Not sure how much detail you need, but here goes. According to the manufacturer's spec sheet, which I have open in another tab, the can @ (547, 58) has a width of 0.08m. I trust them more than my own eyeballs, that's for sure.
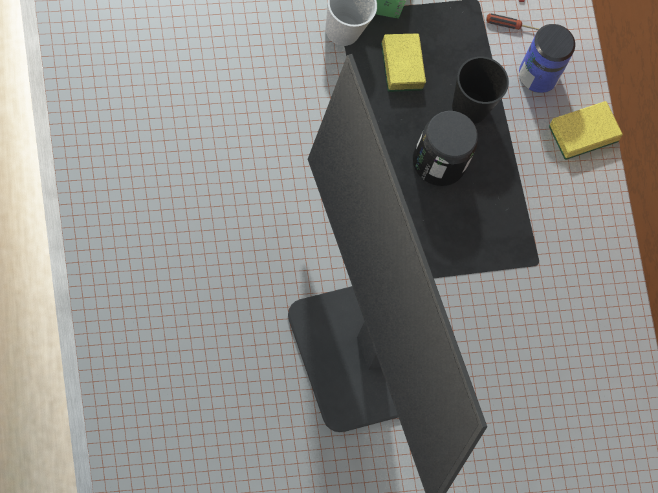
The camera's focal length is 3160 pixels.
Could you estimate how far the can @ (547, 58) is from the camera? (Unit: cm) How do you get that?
Real size ≈ 8.0 cm (your figure)
Endpoints: (529, 49), (566, 67)
Apparent size = √((566 − 529)² + (67 − 49)²) = 41 px
Depth = focal length × real size ÷ apparent size = 3160 × 8.0 ÷ 41 = 616.6 cm
